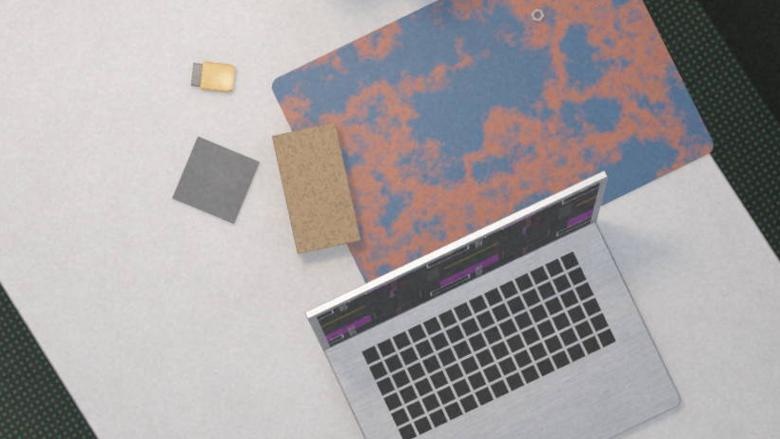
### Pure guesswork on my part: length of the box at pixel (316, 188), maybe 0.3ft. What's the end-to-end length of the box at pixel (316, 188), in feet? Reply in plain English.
The span of the box at pixel (316, 188) along its longest direction is 0.4ft.

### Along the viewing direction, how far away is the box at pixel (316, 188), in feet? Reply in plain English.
The depth of the box at pixel (316, 188) is 7ft.

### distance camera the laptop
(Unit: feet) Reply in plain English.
In camera coordinates, the laptop has a depth of 7ft.

